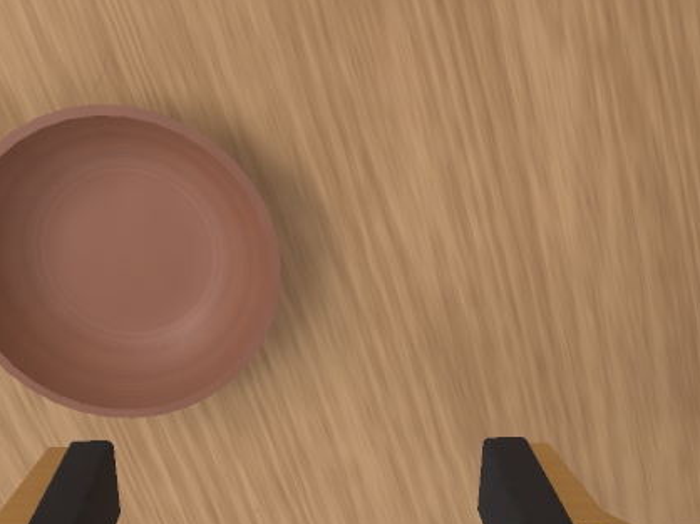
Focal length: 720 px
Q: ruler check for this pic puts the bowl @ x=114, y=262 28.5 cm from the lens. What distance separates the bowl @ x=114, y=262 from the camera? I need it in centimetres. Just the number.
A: 28.5
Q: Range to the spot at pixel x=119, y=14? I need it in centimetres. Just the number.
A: 26.2
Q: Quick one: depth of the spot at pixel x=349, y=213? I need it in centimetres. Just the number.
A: 29.2
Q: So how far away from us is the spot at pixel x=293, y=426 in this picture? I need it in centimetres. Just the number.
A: 31.9
